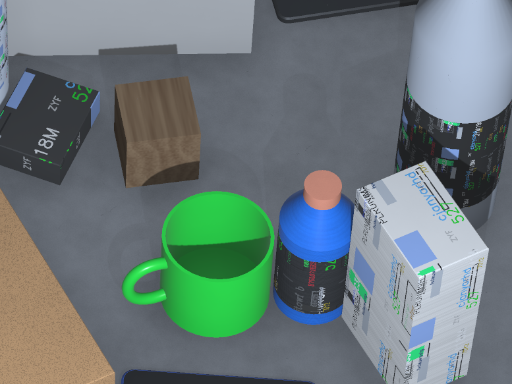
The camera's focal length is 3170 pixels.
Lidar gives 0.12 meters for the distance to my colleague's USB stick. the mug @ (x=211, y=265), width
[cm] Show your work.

Distance ≈ 257.7 cm
Endpoints: (161, 236), (270, 291)
Apparent size = √((270 - 161)² + (291 - 236)²) = 122 px
True size = distance × apparent size / focal length = 257.7 × 122 / 3170 = 9.9 cm
